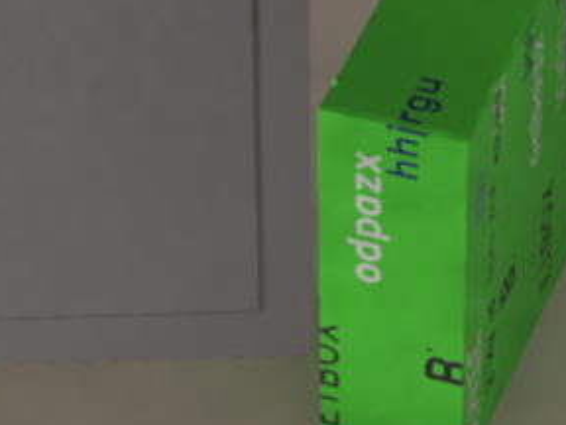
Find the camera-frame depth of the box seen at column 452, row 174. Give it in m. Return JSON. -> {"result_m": 0.763}
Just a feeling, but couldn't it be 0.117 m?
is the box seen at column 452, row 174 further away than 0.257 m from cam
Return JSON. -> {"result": true}
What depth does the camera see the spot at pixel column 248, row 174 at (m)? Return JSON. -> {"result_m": 0.698}
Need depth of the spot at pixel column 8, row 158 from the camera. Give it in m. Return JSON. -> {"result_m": 0.695}
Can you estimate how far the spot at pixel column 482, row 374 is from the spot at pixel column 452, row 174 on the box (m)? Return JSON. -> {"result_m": 0.059}
